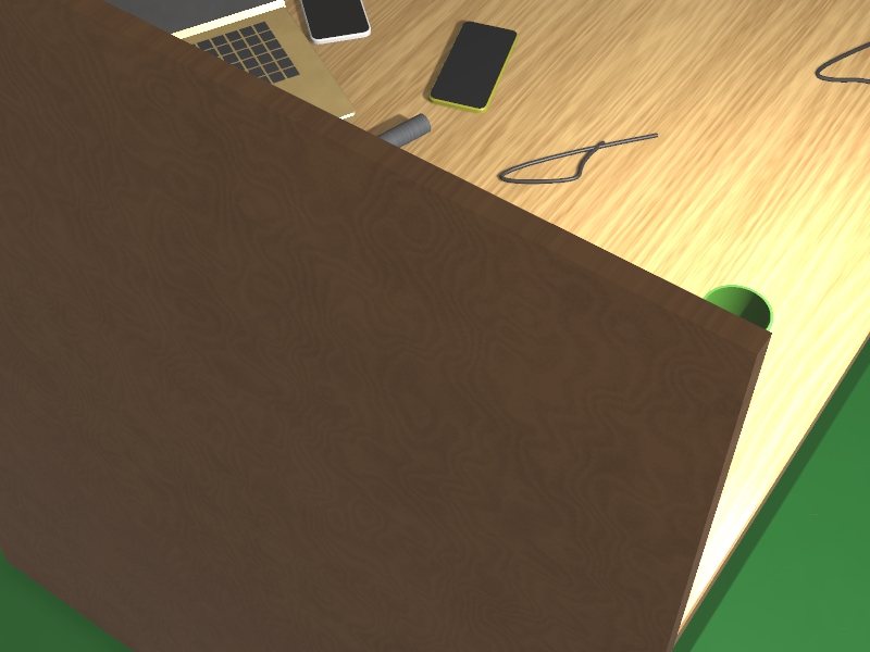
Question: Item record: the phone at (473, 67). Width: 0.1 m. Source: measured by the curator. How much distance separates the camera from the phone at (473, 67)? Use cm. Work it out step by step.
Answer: Real size = 10.0 cm (as stated)
Edges: (446, 55), (500, 79)
Size in the image = sqrt((500 - 446)^2 + (79 - 55)^2) = 59 px
Focal length ≈ 1390 px
Depth = focal length * real size / size in the image = 1390 * 10.0 / 59 = 235.6 cm
